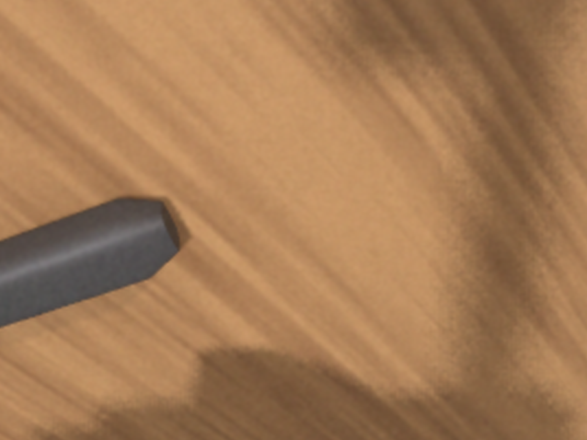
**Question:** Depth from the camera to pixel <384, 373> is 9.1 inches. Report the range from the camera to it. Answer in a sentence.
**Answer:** Seen from the camera, pixel <384, 373> lies at a depth of 9.1 inches.

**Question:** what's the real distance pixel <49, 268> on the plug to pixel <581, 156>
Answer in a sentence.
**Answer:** Measured point to point, pixel <49, 268> on the plug and pixel <581, 156> are 4.4 inches apart.

